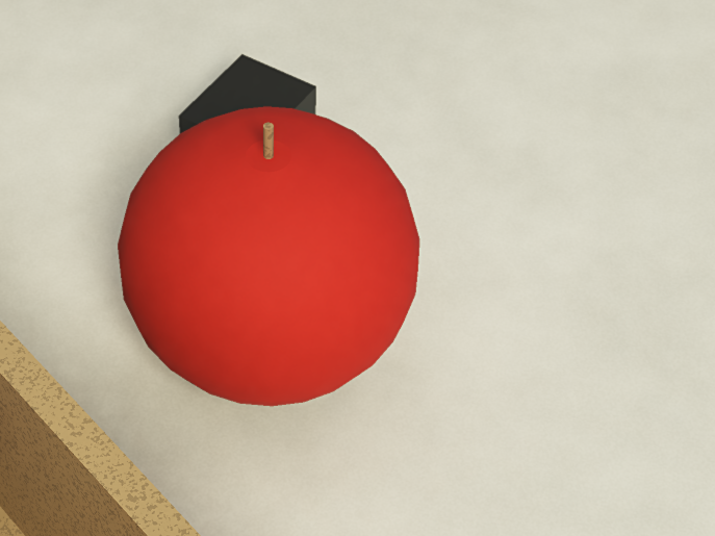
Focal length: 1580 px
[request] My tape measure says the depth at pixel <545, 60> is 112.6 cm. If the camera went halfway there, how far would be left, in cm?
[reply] 56.3 cm
